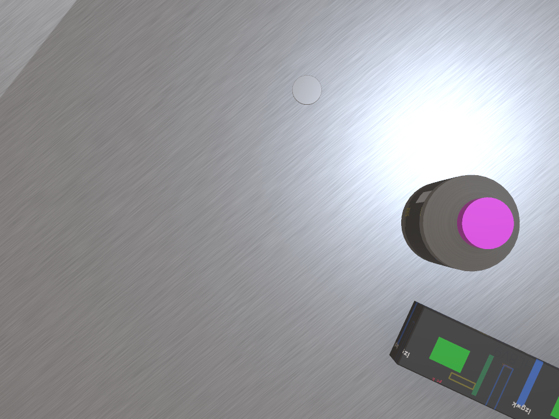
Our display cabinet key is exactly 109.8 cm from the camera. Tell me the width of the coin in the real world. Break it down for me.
Depth ≈ 57.7 cm
Opposite edges: (292, 89), (321, 89)
Apparent size = 321 − 292 = 29 px
Focal length ≈ 780 px
Physical size = depth × apparent size ÷ focal length = 57.7 × 29 ÷ 780 = 2.1 cm
